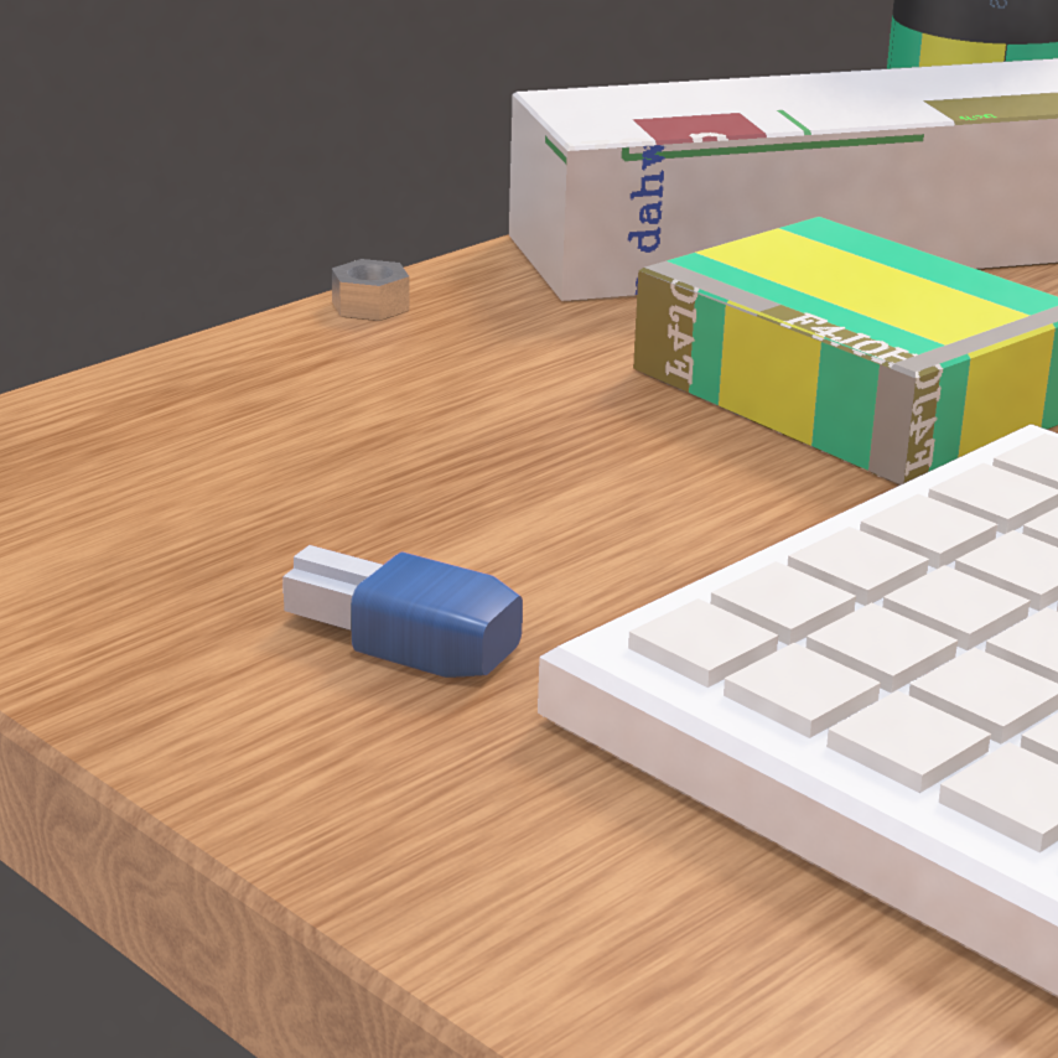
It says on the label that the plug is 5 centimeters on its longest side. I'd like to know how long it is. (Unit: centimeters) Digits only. 5
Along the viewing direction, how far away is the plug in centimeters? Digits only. 44
